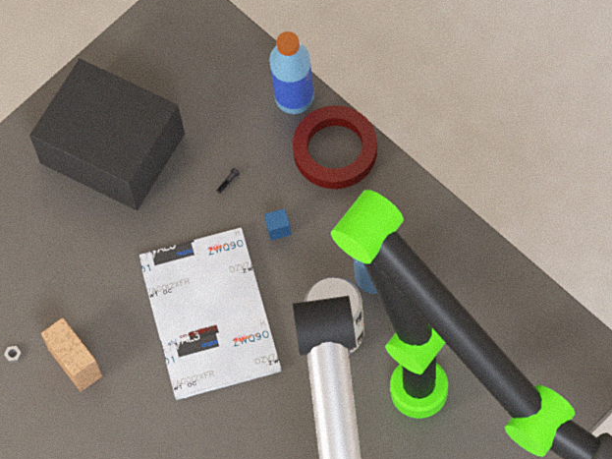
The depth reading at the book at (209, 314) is 9.4 ft.
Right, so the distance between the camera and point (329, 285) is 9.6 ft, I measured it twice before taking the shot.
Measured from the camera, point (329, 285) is 9.6 ft away.
